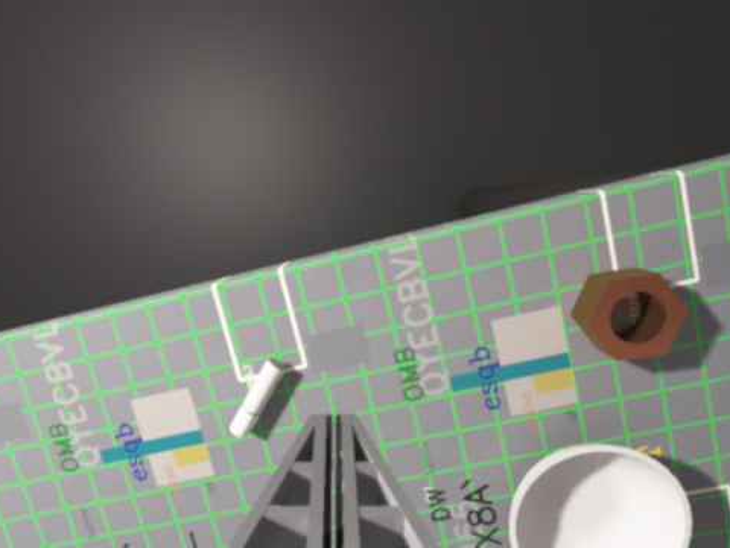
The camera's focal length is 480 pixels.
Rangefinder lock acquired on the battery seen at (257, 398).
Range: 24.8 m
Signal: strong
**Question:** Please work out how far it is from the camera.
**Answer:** I think there's been a mix-up: it looks like 24.8 centimeters, not 24.8 m.

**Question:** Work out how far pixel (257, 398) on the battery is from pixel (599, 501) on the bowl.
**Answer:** Roughly 18.7 centimeters

